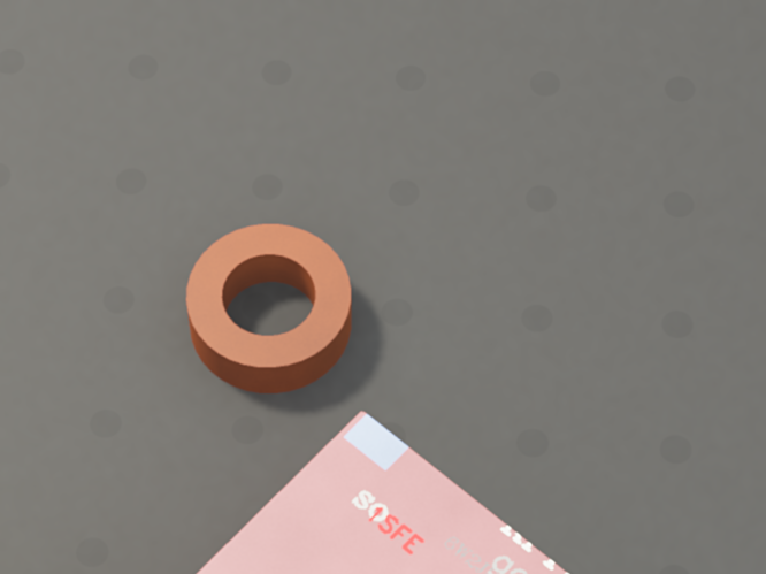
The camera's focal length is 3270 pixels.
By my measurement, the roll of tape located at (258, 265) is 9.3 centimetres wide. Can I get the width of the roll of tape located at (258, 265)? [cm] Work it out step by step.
Physical span ≈ 9.3 cm (from the question)
There's nothing to calculate: the width is 9.3 cm.
